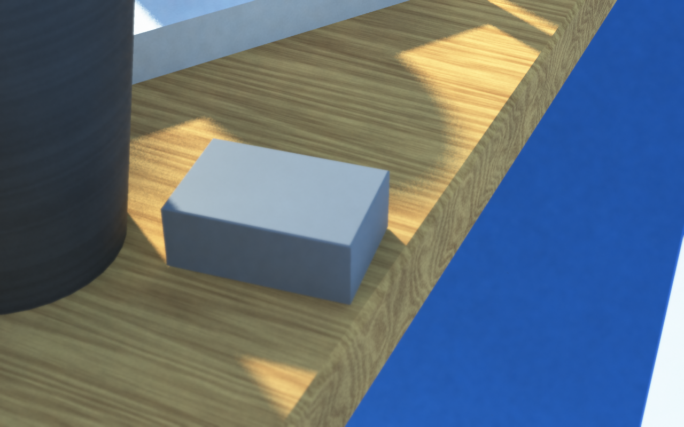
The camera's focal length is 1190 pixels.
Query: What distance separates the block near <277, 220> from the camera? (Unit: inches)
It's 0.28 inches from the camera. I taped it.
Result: Roughly 11.6 inches. The 0.28 inches figure must have the wrong number or unit.
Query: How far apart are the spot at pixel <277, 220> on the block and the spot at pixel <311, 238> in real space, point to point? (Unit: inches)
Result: Roughly 0.4 inches
